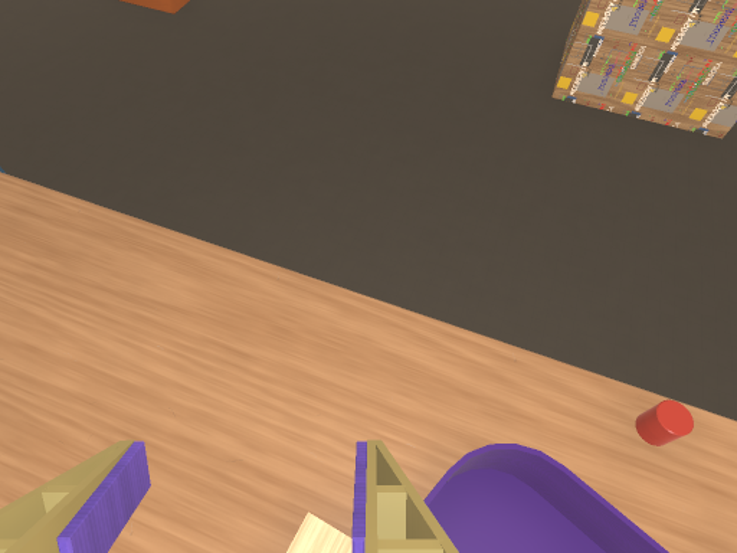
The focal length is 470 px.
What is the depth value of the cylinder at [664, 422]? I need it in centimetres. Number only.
35.3
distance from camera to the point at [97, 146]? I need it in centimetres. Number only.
147.2
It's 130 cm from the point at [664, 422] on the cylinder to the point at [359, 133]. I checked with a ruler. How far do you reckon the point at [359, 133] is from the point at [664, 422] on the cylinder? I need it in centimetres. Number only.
130
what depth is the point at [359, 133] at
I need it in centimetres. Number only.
149.1
